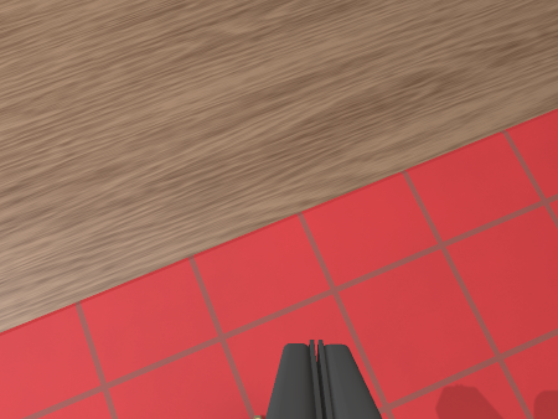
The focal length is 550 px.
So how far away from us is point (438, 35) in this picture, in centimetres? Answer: 104.5 cm
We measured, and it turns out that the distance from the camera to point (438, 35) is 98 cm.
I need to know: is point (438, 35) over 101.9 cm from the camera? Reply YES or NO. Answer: NO
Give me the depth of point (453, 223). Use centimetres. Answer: 24.8 cm
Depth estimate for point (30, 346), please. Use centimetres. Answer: 22.9 cm
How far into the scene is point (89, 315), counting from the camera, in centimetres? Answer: 23.3 cm
